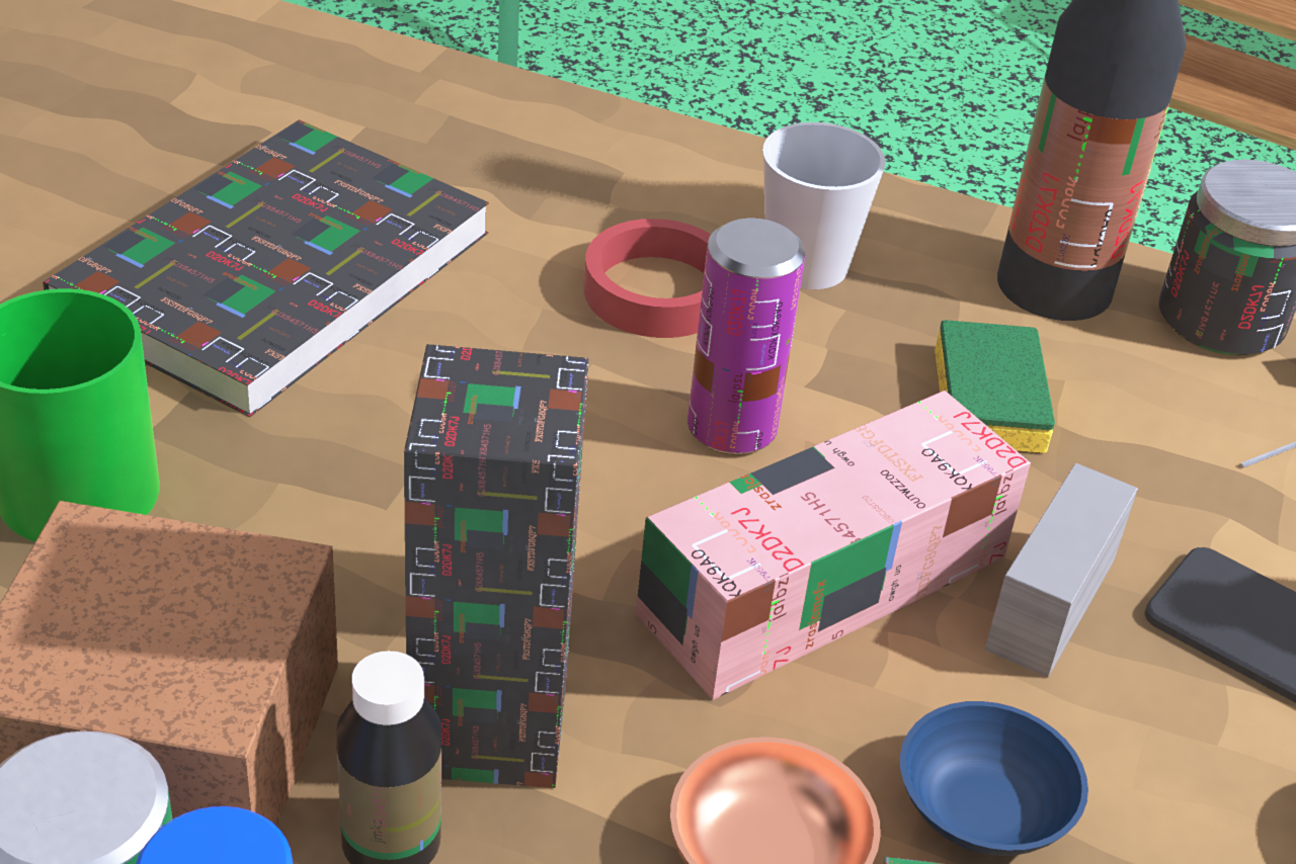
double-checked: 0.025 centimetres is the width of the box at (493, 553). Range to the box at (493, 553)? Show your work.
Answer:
0.025 centimetres can't be right, so I'll go by the picture.
Physical size ~ 7.2 cm
Endpoints: (405, 560), (573, 571)
Size in the image = sqrt((573 - 405)**2 + (571 - 560)**2) = 168 px
Focal length ~ 1920 px
Depth = focal length * physical size / size in the image = 1920 * 7.2 / 168 = 82.3 cm
